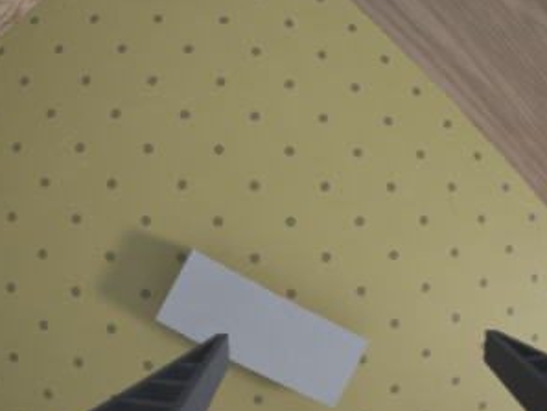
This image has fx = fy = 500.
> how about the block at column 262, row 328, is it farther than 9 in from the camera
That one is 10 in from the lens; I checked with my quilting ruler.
Yes.
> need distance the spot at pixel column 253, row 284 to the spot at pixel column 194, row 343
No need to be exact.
2 in.
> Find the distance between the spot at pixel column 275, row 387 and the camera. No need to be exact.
11 in.
